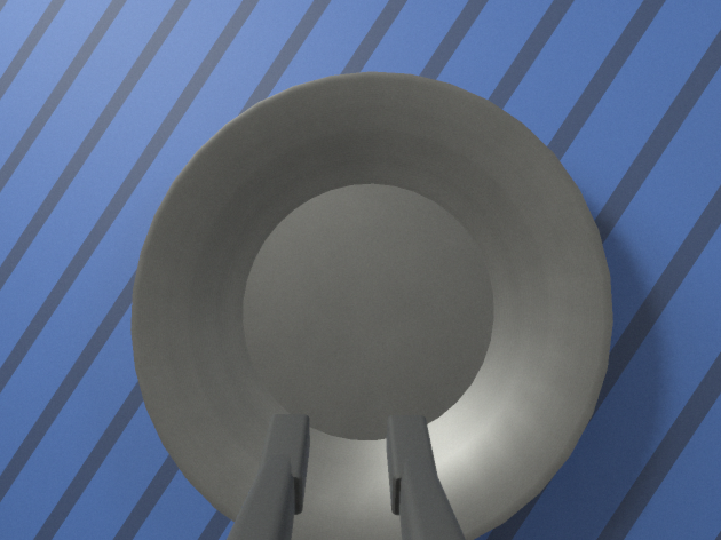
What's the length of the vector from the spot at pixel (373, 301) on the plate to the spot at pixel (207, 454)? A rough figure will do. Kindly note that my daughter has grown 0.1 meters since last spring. 0.09 meters
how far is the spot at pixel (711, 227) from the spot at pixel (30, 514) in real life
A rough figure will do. 0.3 meters
